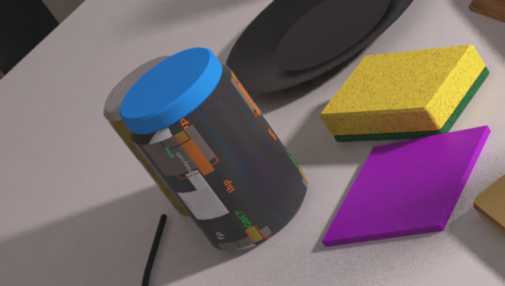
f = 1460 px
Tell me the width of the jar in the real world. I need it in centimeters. about 8.5cm
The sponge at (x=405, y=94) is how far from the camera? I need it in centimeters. about 105.2cm
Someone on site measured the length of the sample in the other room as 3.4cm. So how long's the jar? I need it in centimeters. about 15cm
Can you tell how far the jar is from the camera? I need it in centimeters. about 101.7cm
